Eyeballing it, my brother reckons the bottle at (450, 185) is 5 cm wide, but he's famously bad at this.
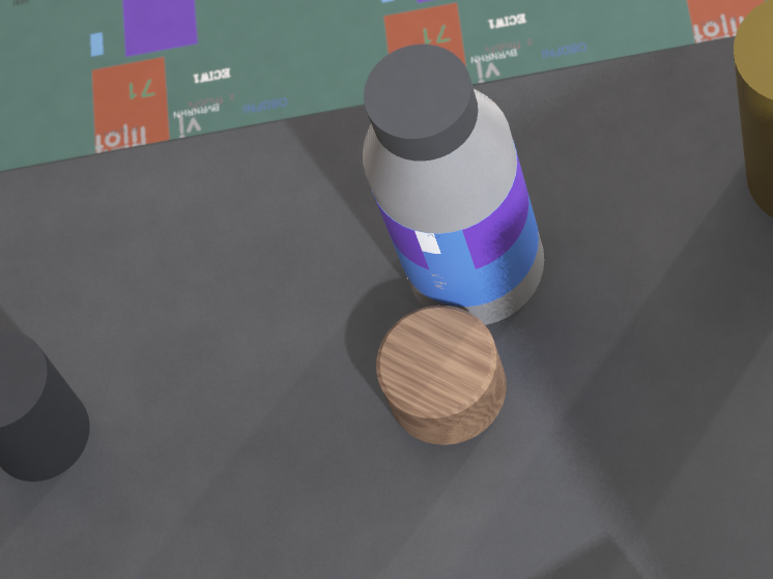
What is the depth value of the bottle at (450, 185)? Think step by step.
Physical size ~ 4.2 cm
Endpoints: (378, 205), (519, 163)
Size in pixels = sqrt((519 - 378)**2 + (205 - 163)**2) = 147 px
Focal length ~ 2350 px
Depth = focal length * physical size / size in pixels = 2350 * 4.2 / 147 = 67.1 cm
